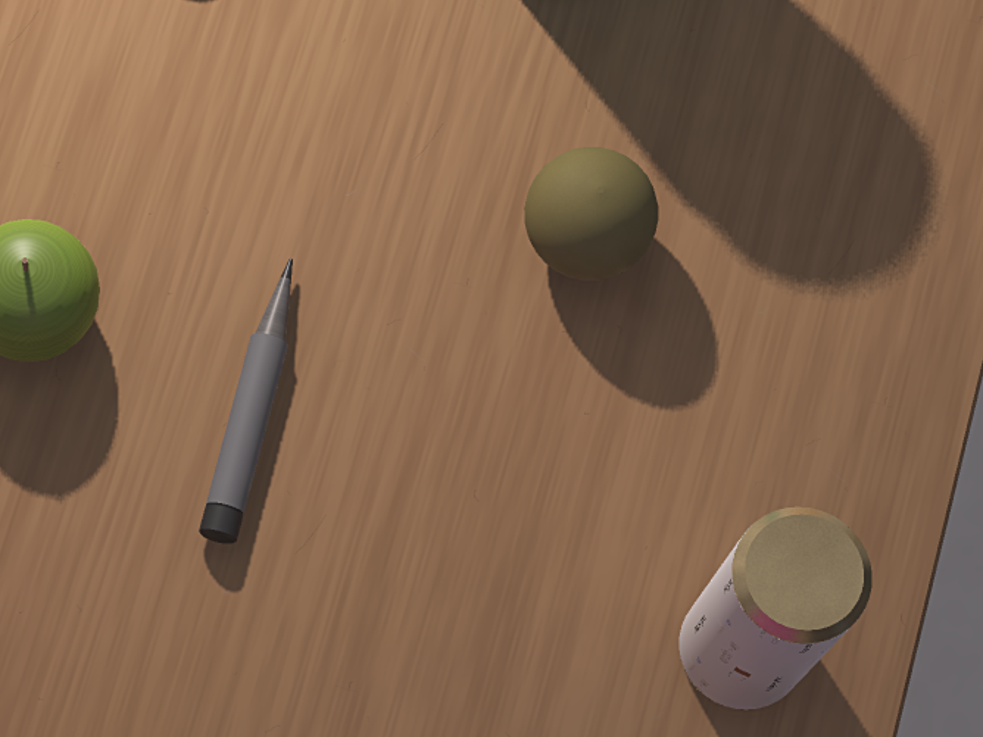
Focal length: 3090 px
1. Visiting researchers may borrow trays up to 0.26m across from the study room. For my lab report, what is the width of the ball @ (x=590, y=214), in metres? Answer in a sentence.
The width across the ball @ (x=590, y=214) works out to 0.06m.
